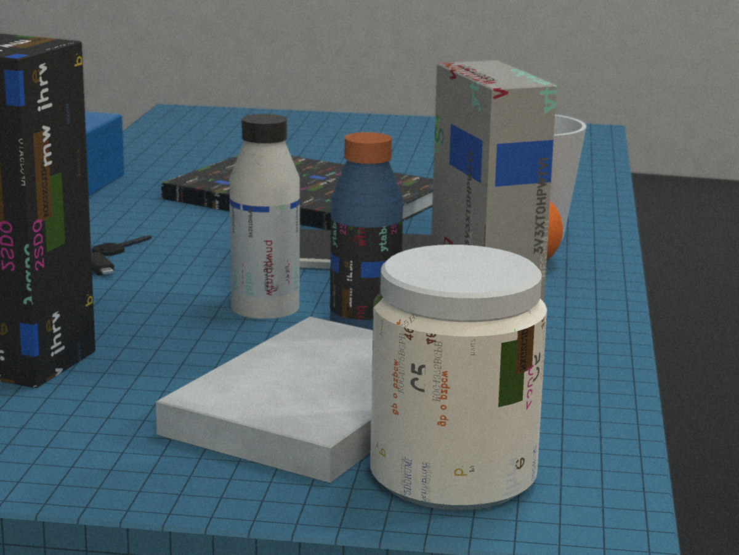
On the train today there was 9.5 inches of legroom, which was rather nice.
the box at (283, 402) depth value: 32.3 inches
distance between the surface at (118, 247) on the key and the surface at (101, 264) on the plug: 2.3 inches
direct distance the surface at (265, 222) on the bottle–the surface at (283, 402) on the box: 7.7 inches
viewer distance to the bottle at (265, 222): 38.8 inches
